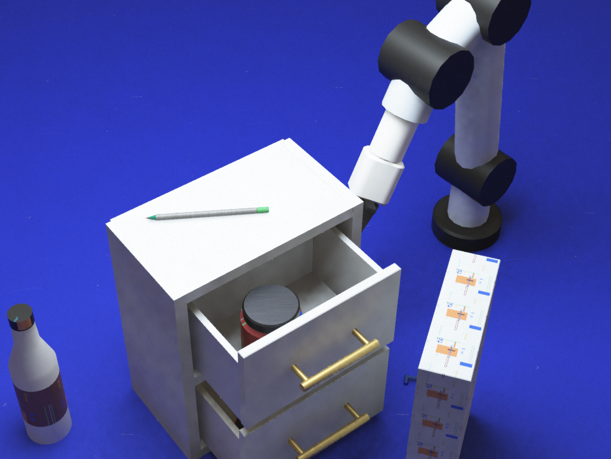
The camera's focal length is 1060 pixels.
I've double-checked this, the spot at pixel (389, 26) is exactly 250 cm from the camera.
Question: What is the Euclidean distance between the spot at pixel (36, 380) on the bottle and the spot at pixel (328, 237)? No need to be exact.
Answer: 47 cm

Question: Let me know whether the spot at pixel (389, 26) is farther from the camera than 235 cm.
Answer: yes

